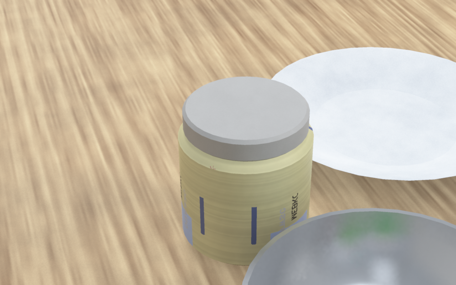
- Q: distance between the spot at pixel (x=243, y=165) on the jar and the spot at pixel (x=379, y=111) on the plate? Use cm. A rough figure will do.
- The 3D distance between the spot at pixel (x=243, y=165) on the jar and the spot at pixel (x=379, y=111) on the plate comes to 23 centimeters.
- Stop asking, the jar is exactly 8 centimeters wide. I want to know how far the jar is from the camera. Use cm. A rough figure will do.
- Measured from the camera, the jar is 45 centimeters away.
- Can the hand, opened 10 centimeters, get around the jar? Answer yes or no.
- yes
